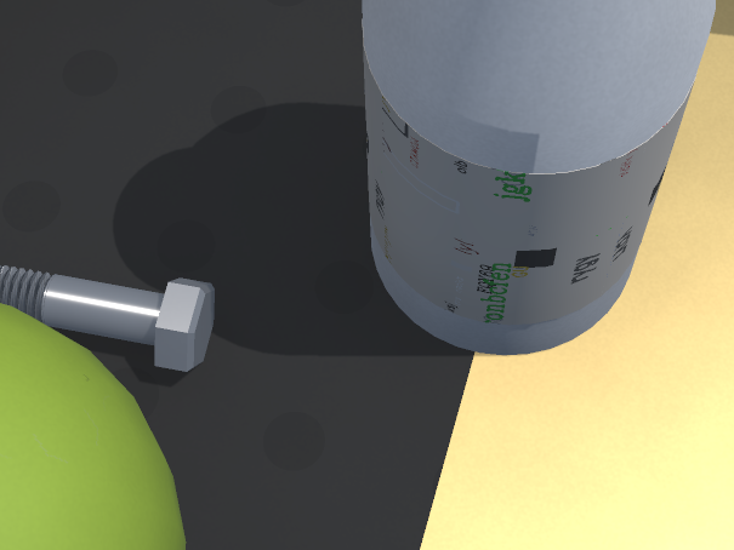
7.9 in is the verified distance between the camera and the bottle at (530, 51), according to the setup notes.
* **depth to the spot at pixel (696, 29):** 8.3 in.
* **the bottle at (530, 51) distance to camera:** 7.9 in.
